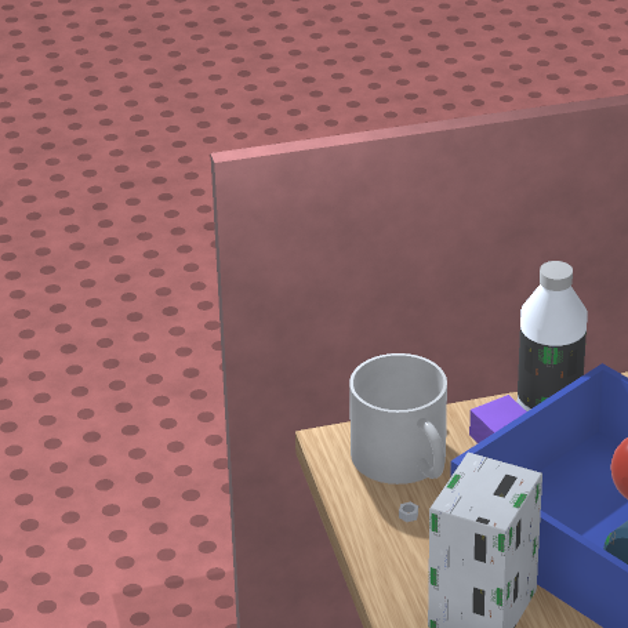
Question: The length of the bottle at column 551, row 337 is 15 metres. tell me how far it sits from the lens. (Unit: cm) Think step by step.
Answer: 15 metres can't be right, so I'll go by the picture.
Real size ≈ 13.1 cm
Edges: (550, 396), (556, 261)
Size in the image = √((556 - 550)² + (396 - 261)²) = 135 px
Focal length ≈ 2080 px
Distance from the camera = focal length · real size / size in the image = 2080 · 13.1 / 135 = 201.8 cm
